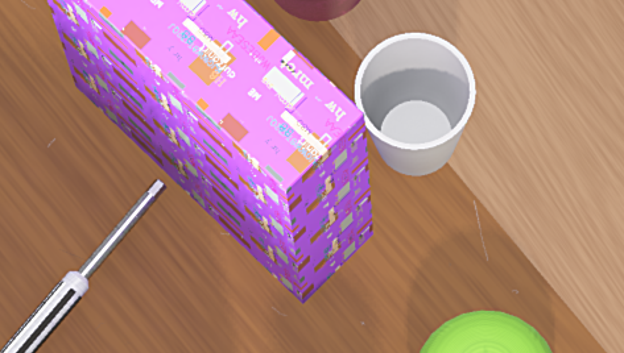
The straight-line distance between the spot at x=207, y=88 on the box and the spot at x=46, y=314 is 0.29 m.
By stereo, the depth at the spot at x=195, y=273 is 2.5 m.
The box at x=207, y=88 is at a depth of 2.23 m.
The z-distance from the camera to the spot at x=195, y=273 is 2.5 m.
